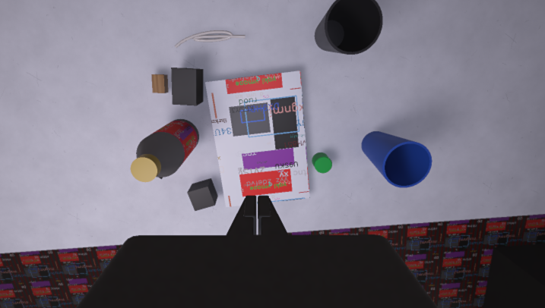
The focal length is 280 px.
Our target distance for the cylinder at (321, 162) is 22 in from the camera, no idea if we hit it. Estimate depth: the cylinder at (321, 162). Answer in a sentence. It's 18.1 in away.
